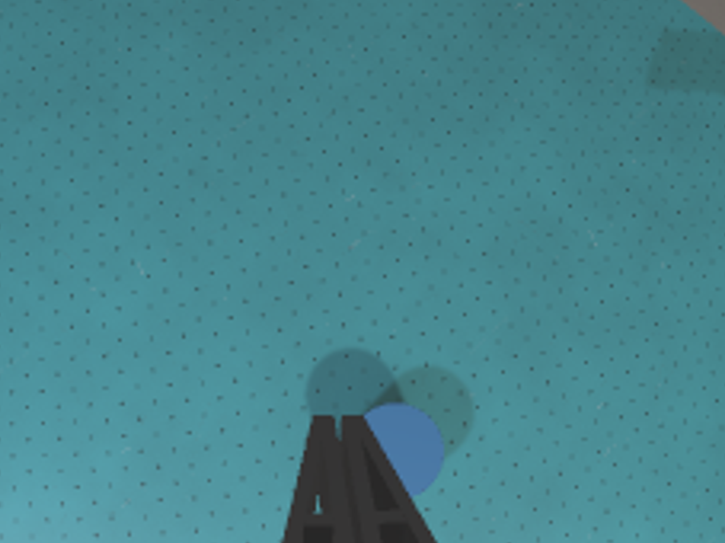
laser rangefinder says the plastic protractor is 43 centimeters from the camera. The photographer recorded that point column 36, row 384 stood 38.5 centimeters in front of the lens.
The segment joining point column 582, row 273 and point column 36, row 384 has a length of 30.6 centimeters.
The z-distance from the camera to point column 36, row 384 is 38.5 centimeters.
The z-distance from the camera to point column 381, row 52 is 47.2 centimeters.
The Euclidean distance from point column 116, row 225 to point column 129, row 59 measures 10.5 centimeters.
